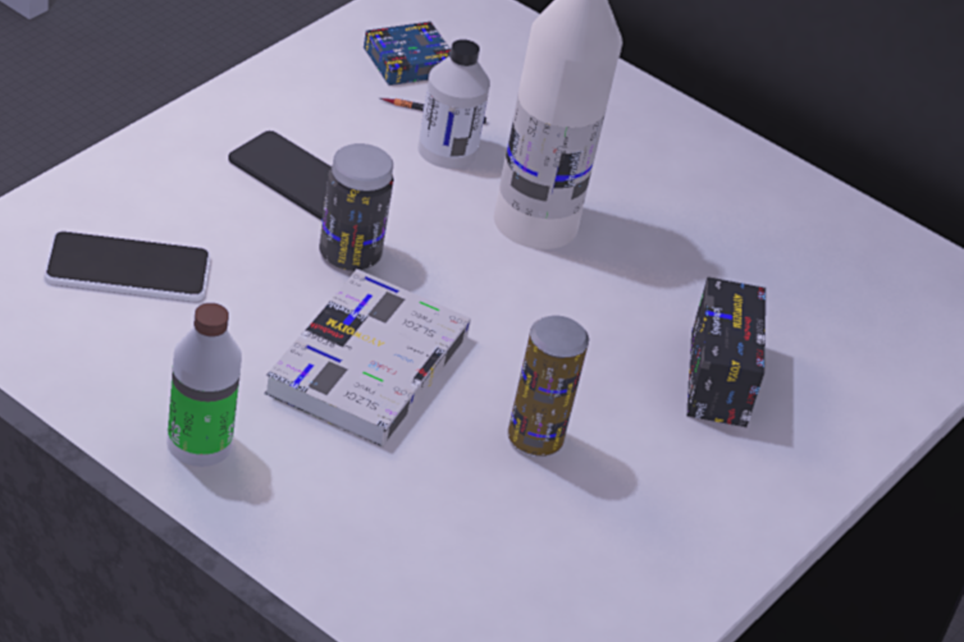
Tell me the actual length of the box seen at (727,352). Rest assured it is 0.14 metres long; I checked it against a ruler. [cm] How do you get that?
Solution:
True size: about 14.0 cm (your figure)
No estimate is needed, so the answer is 14.0 cm.
